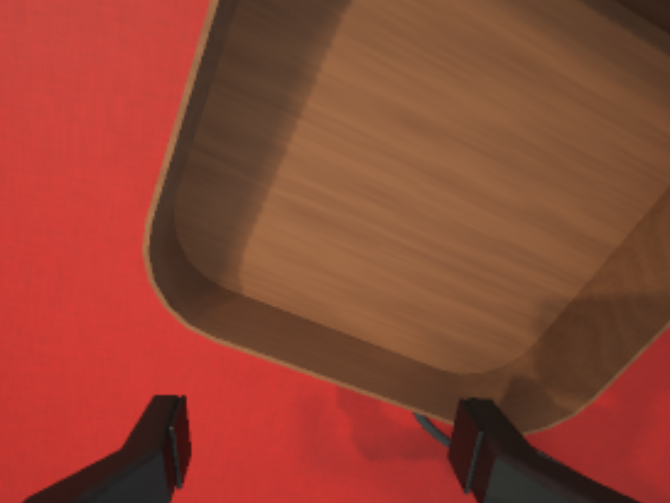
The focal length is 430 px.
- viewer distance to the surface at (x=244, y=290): 8 in
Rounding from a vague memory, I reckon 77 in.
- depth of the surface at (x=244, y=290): 8 in
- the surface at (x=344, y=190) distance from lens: 8 in
